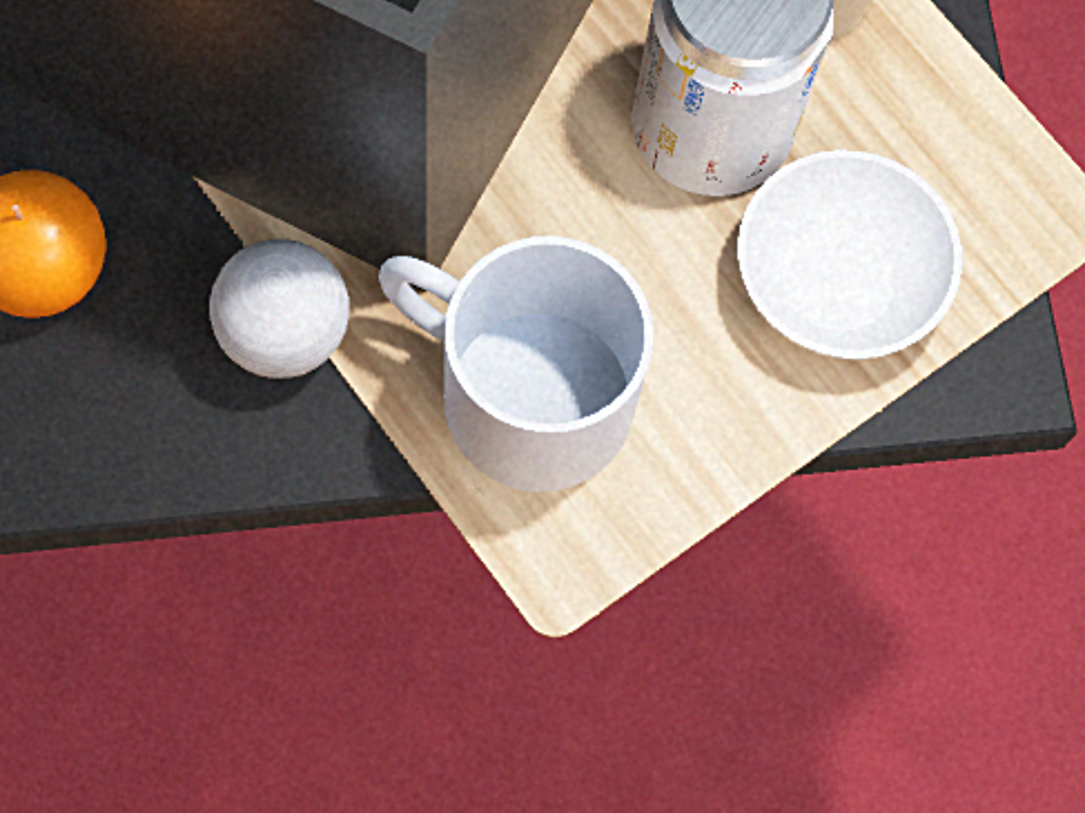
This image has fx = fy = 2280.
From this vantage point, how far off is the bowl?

about 0.964 m

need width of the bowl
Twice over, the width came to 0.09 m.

0.09 m

